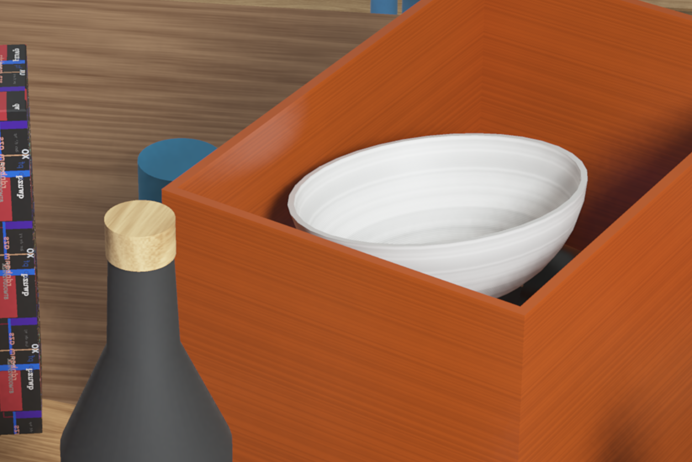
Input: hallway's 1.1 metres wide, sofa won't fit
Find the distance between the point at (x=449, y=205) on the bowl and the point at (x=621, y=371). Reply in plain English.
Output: Just about 0.14 metres.
